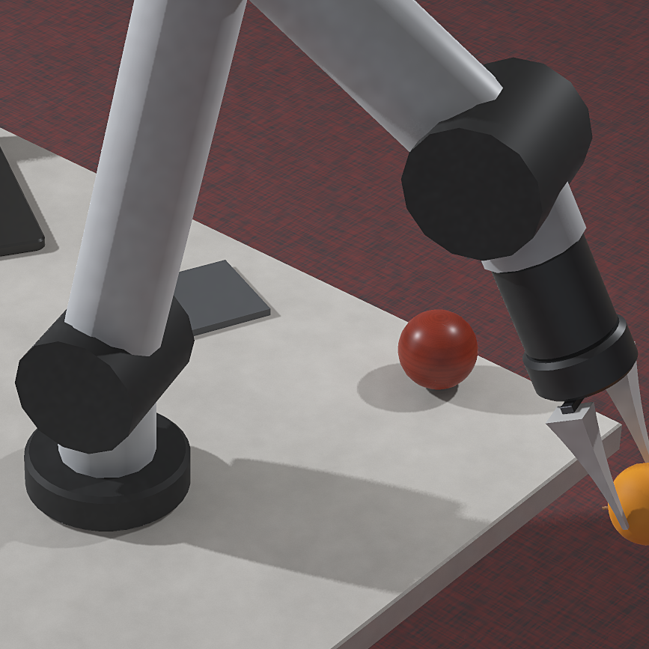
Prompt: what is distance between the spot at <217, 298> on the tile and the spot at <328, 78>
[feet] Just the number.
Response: 7

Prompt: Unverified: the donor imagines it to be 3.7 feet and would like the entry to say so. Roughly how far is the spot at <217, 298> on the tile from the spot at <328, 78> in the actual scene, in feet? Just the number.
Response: 7

